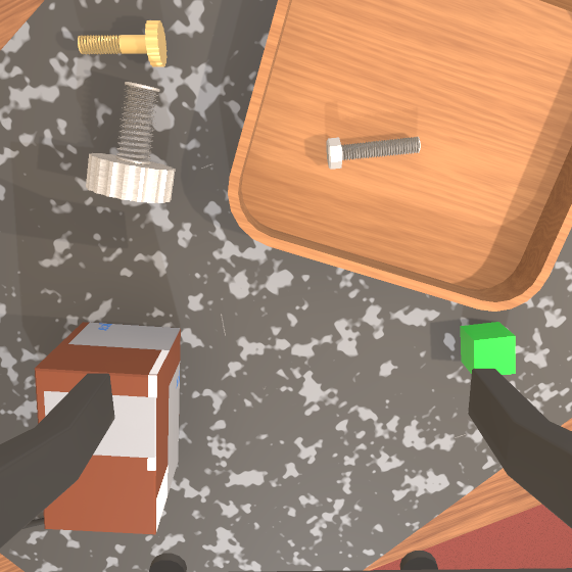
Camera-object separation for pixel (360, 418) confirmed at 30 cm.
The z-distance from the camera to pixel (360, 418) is 30 cm.
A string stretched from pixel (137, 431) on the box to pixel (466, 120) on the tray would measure 21.1 cm.
